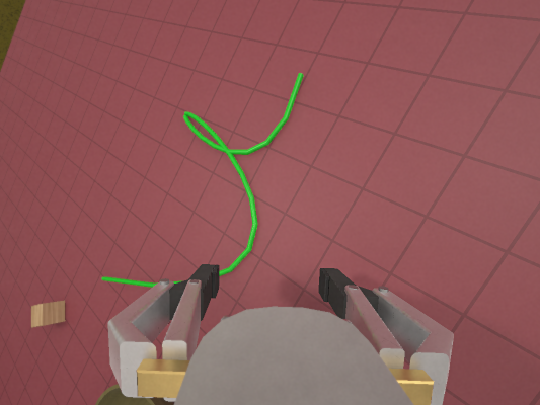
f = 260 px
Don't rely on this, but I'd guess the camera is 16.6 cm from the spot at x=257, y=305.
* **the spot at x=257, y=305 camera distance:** 21.9 cm
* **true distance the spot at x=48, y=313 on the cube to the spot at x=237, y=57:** 38.4 cm
